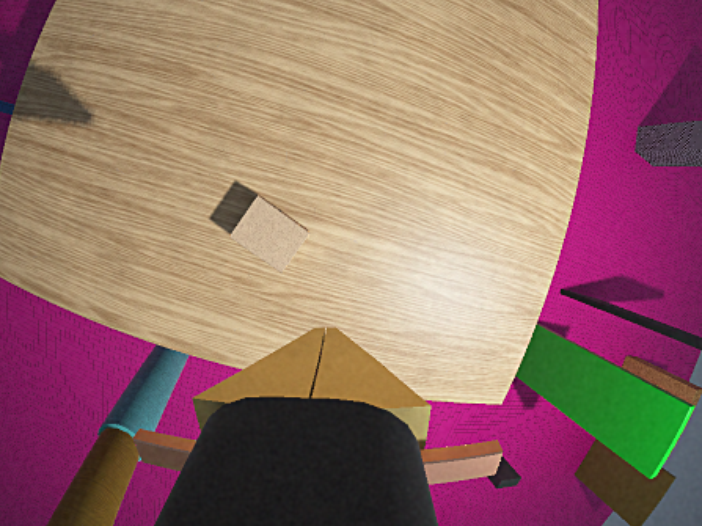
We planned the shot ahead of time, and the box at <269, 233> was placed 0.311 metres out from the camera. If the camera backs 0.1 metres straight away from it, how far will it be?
0.411 metres
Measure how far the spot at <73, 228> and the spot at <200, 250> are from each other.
0.15 metres
